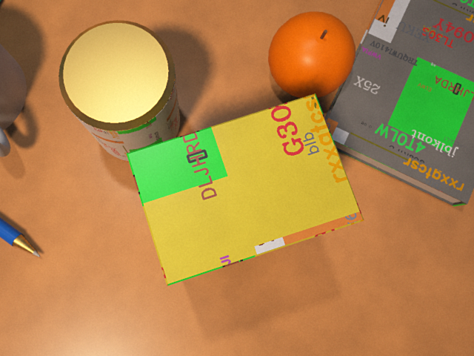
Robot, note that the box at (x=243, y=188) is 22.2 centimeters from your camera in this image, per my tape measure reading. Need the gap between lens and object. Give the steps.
Depth = 22.2 cm (from the question)
Answer: 22.2 cm
